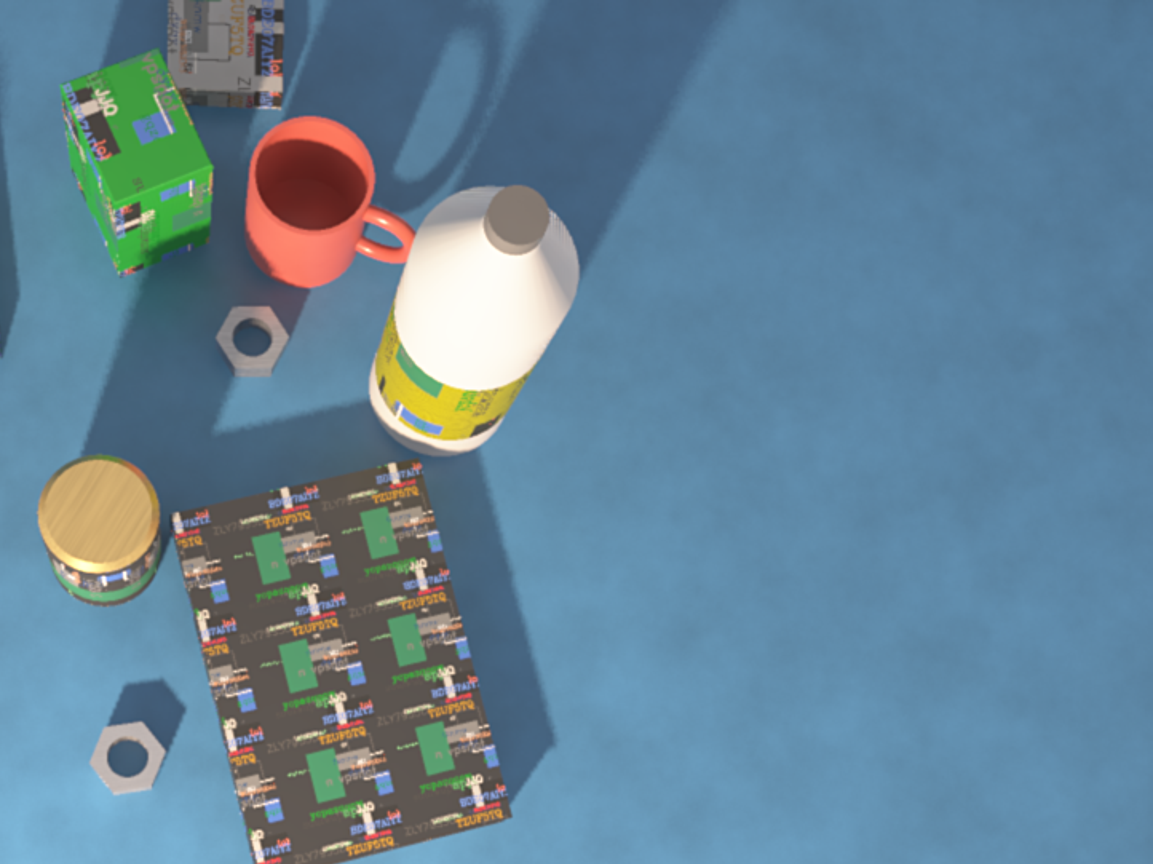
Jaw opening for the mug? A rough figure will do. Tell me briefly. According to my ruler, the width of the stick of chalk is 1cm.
Approximately 8cm.
